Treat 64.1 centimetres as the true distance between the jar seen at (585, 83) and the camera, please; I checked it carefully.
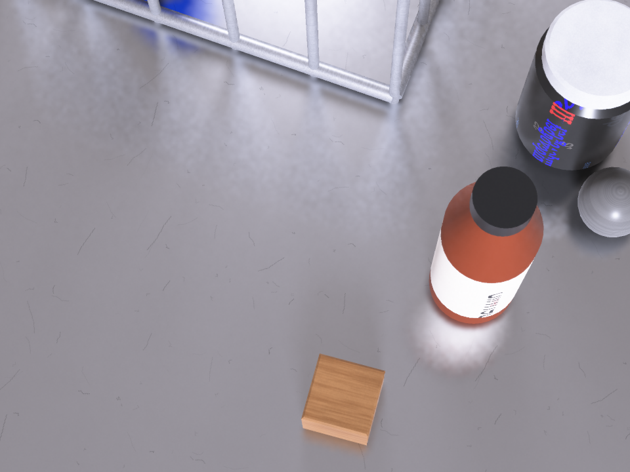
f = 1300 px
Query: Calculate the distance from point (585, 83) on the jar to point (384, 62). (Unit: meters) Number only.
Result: 0.152
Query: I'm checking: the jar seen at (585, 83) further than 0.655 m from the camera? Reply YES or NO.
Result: NO
